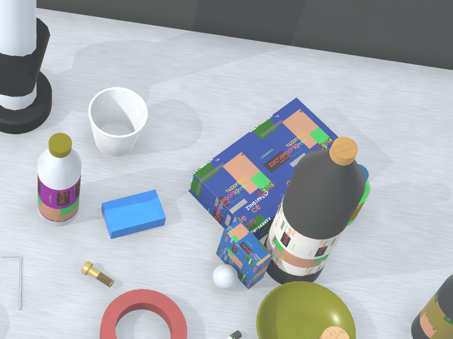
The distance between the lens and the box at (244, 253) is 140 cm.
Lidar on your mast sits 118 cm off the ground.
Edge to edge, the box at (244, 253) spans 9 cm.
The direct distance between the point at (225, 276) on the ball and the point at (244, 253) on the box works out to 5 cm.
